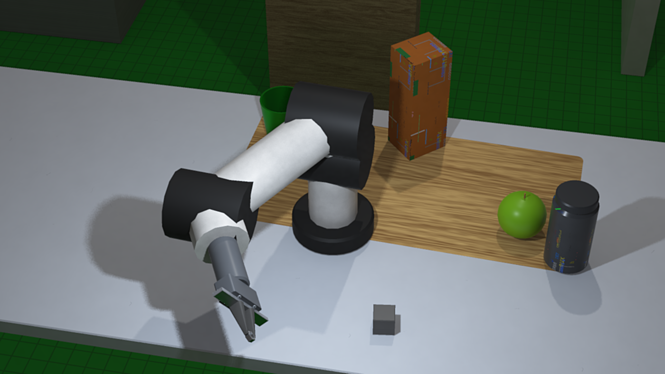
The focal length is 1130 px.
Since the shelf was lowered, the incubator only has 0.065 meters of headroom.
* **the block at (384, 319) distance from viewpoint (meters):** 1.67
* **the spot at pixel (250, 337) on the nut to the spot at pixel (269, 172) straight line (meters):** 0.27
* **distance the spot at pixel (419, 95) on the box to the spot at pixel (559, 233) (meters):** 0.35
